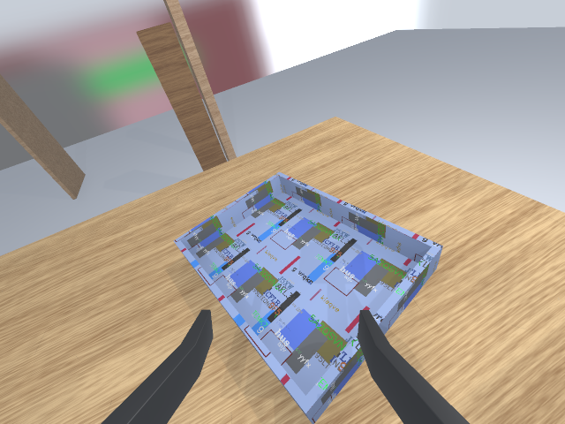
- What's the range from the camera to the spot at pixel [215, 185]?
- 40.3 cm
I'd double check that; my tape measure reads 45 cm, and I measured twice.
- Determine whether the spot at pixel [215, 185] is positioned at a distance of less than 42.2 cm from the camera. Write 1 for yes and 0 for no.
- 0
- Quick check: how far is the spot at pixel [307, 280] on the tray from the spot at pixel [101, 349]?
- 22 cm
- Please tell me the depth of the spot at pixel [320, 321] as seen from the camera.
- 22.8 cm
